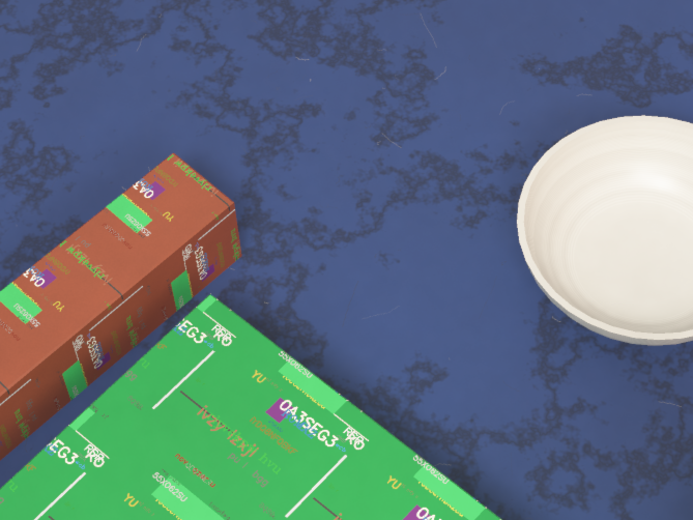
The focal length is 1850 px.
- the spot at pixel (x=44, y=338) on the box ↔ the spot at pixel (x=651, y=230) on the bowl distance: 27.5 centimetres.
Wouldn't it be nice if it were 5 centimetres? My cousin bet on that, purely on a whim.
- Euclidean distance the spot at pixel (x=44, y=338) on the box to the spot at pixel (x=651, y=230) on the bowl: 27.5 centimetres.
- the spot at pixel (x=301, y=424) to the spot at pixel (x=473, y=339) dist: 11.5 centimetres.
